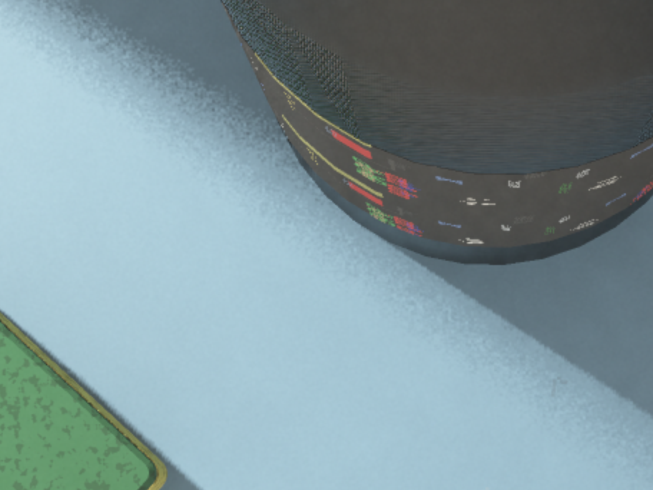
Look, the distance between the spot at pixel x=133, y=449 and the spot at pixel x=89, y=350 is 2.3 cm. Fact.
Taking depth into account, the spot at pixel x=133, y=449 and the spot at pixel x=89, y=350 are 2.3 cm apart.
